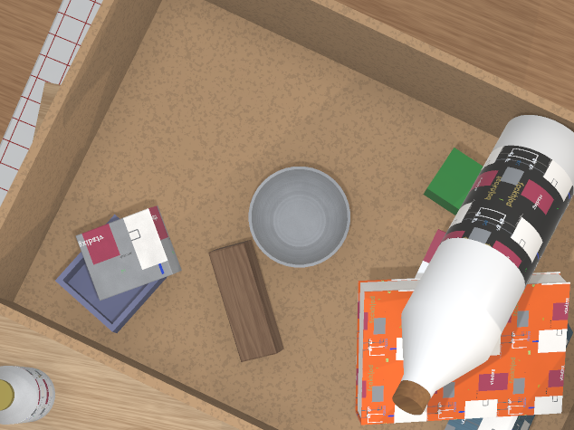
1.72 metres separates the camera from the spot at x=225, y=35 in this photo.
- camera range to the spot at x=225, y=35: 1.72 metres.
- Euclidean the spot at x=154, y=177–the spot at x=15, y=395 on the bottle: 0.3 metres.
